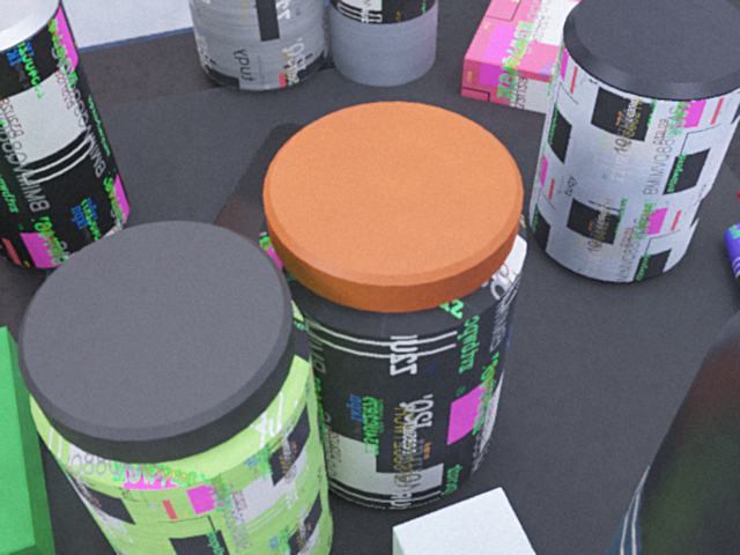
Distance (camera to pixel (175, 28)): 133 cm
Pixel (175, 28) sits 133 cm from the camera.
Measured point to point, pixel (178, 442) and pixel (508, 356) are 16 cm apart.
